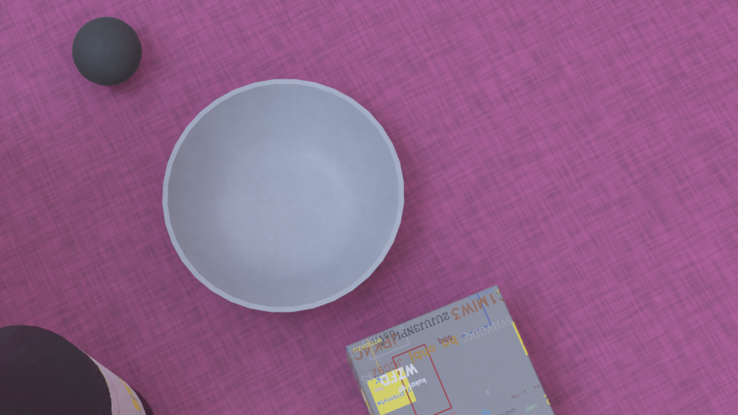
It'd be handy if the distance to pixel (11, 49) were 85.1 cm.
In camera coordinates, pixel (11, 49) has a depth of 87.8 cm.
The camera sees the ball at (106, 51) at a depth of 83.4 cm.
